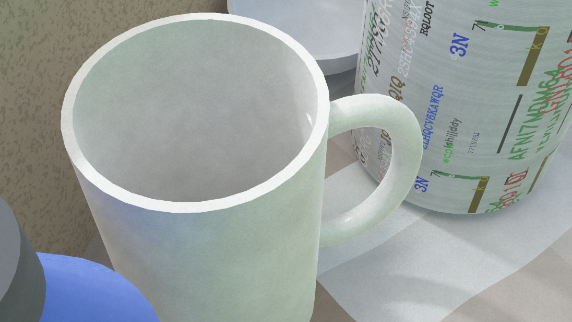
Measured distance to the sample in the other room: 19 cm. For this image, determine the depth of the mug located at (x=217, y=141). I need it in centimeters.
Roughly 24.4 cm.
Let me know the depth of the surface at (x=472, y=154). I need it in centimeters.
Roughly 25.1 cm.
